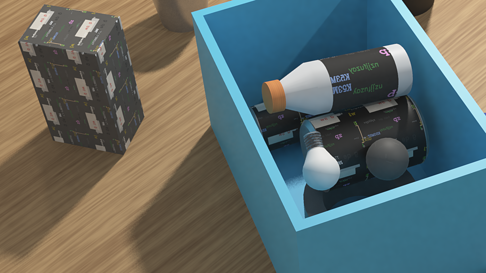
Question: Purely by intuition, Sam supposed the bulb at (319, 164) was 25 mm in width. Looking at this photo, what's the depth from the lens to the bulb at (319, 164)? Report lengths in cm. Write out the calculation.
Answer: Physical size ≈ 2.9 cm
Edge pixels: (305, 160), (336, 160)
Size in the image = 336 − 305 = 31 px
Focal length ≈ 970 px
Distance = focal length × physical size / size in the image = 970 × 2.9 / 31 = 90.7 cm
